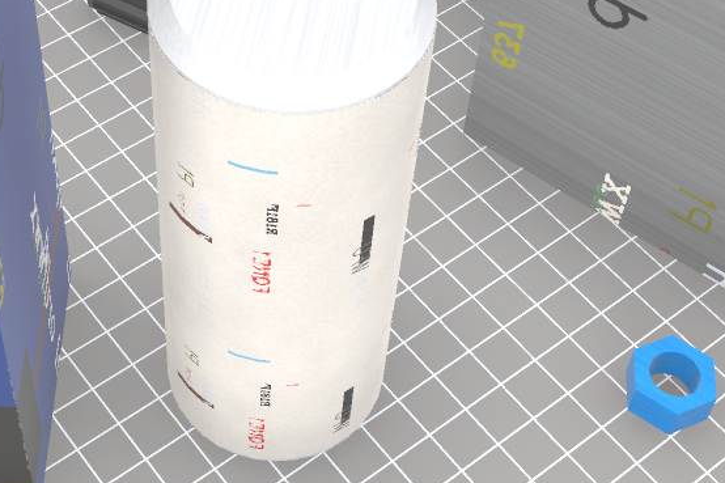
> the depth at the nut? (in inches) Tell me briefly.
The nut sits about 14.5in away.
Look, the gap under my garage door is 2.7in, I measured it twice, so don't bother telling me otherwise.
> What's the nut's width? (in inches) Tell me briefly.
Close to 0.8in.
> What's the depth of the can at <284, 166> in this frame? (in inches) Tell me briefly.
10.5in from the camera.
